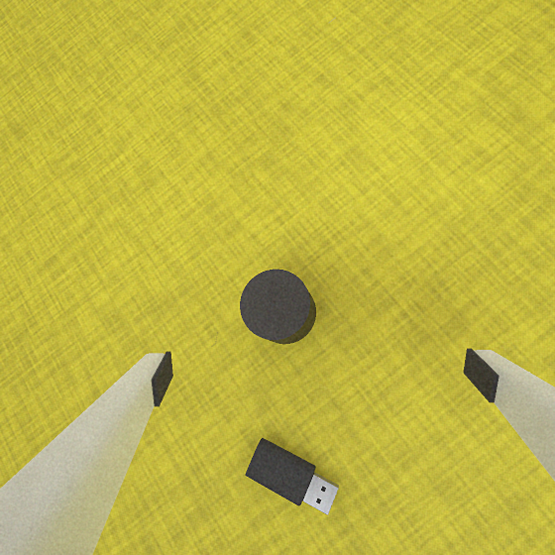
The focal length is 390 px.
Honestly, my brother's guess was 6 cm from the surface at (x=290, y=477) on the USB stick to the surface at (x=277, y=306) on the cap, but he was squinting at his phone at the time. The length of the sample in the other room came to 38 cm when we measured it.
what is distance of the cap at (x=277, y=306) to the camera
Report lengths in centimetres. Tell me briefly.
It's 17.2 cm away.

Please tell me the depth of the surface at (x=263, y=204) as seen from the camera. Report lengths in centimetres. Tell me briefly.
The depth is 21.4 cm.

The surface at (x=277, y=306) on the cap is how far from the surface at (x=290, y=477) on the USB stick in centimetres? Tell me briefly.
It's about 7.5 cm.

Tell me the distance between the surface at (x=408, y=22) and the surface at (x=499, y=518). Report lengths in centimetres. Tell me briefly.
25.1 cm

